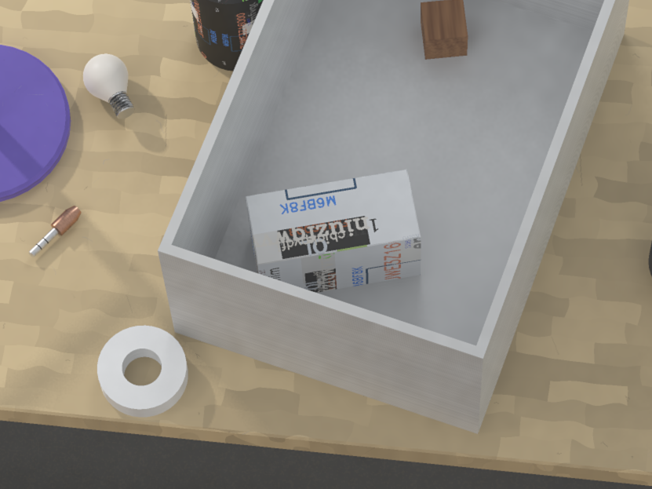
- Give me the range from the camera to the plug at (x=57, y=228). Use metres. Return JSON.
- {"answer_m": 2.32}
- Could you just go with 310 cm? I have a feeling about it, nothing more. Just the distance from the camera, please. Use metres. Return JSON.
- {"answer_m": 2.32}
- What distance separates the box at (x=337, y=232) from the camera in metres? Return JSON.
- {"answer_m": 2.23}
